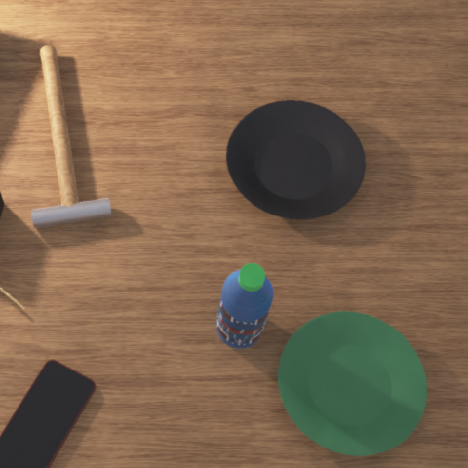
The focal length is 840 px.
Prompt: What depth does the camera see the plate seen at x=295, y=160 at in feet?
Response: 4 feet

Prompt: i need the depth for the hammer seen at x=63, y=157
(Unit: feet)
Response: 4 feet

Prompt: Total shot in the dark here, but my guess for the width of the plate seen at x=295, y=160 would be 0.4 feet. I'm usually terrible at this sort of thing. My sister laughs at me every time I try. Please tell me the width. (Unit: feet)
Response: 0.7 feet

